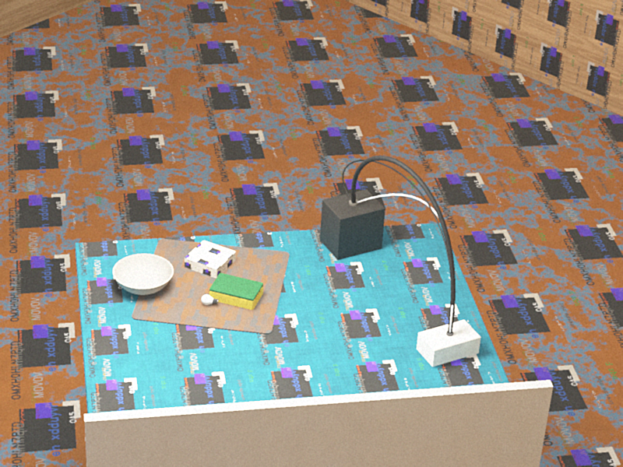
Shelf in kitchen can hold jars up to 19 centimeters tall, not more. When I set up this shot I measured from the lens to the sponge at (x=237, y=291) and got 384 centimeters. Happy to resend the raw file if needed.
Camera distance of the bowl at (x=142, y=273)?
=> ~393 centimeters.
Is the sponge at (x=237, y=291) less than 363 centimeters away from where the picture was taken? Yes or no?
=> No.
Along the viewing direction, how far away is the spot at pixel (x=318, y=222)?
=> ~608 centimeters.
